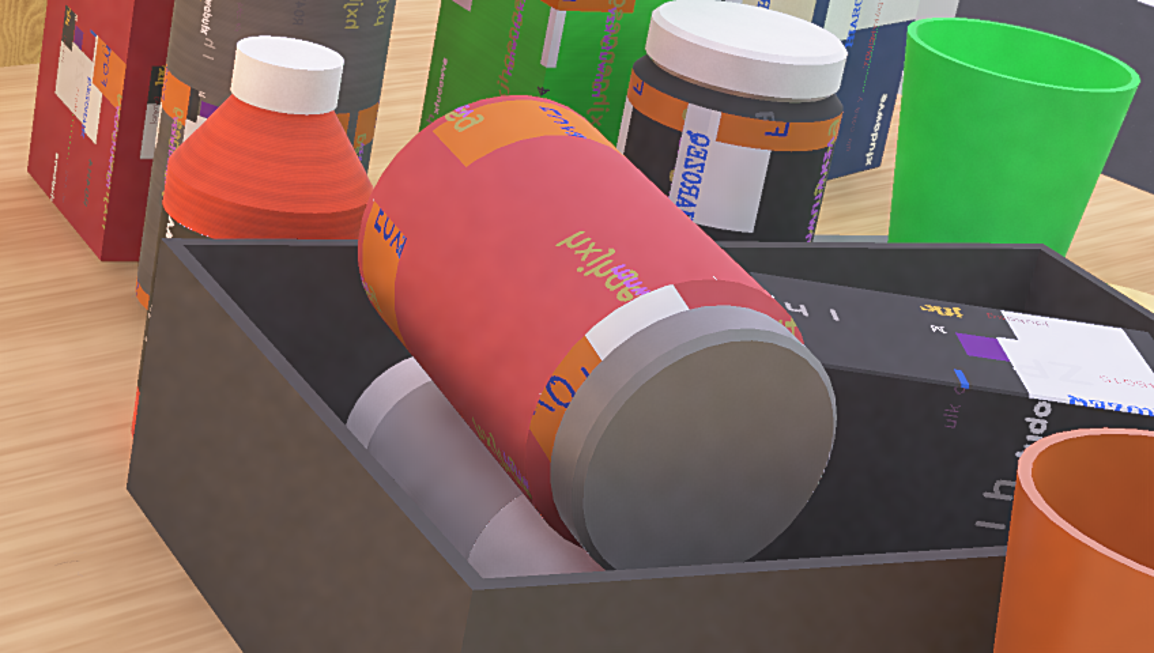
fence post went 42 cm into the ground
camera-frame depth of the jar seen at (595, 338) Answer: 61 cm
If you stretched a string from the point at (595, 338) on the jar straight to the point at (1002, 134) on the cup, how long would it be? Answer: 41 cm
